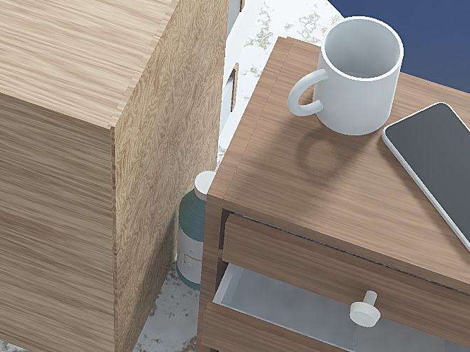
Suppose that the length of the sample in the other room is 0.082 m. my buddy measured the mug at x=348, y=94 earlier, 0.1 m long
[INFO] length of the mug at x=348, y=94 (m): 0.1
